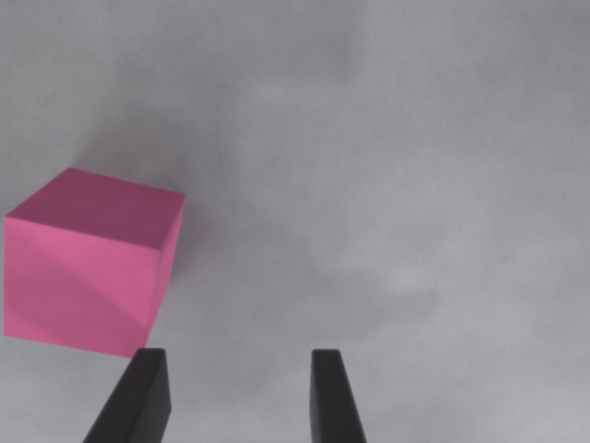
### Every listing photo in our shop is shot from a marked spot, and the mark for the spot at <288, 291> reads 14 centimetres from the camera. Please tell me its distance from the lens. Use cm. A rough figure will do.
14 centimetres

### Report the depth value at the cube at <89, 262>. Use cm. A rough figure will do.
~9 centimetres

